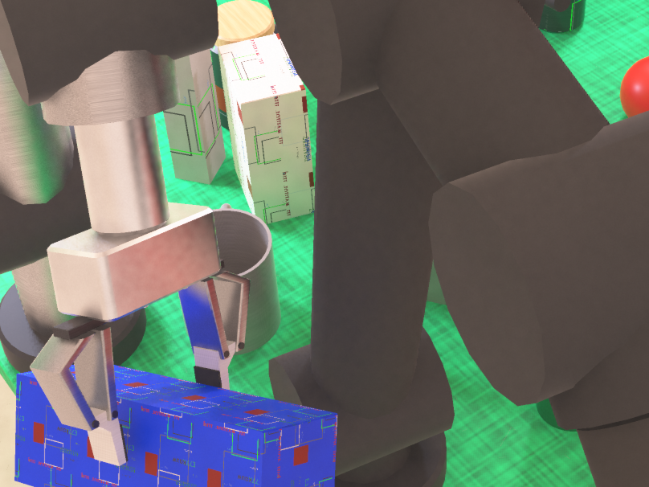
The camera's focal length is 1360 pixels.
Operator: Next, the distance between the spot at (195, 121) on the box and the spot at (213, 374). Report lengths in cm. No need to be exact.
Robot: 53 cm
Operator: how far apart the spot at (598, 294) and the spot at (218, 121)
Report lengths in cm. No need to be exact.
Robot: 88 cm
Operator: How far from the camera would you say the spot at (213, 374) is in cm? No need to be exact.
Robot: 87 cm
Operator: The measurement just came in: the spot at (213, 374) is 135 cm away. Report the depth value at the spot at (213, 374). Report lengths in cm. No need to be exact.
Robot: 135 cm
